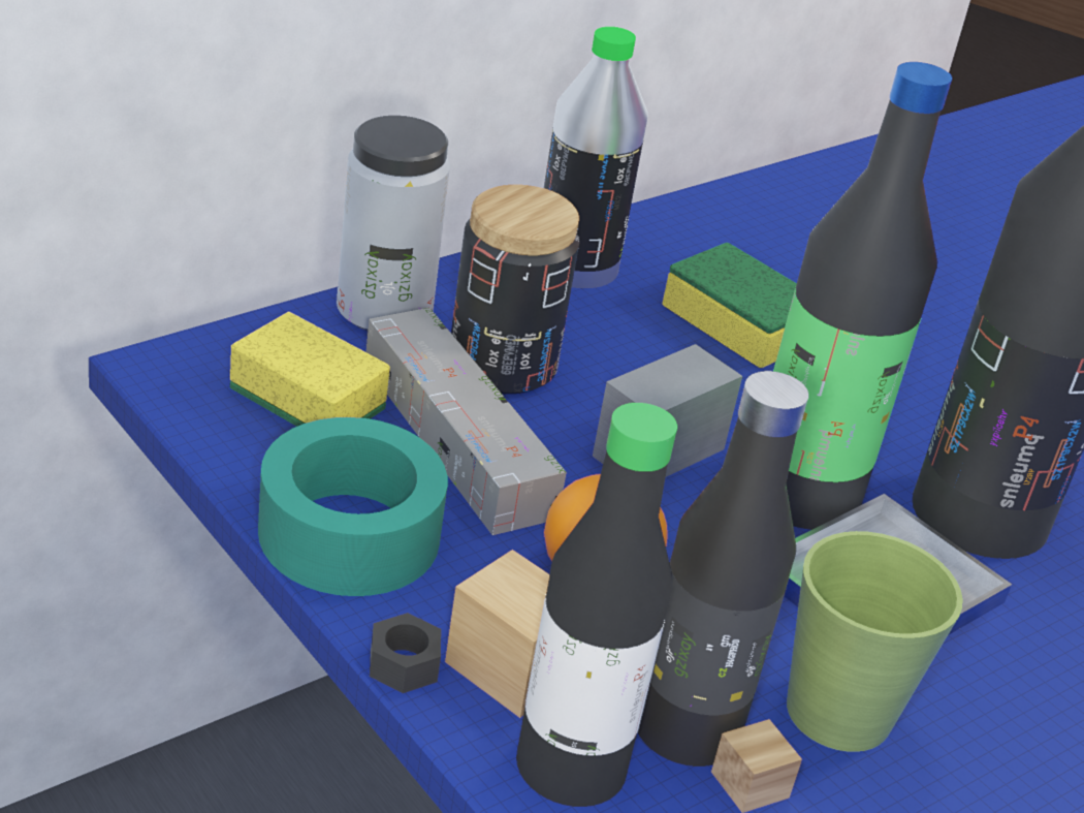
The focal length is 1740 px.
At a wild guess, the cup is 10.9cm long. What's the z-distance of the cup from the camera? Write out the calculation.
Actual size ≈ 11.9 cm
Edges: (798, 727), (908, 542)
Size in pixels = √((908 − 798)² + (727 − 542)²) = 215 px
Depth = focal length × actual size ÷ size in pixels = 1740 × 11.9 ÷ 215 = 96.3 cm
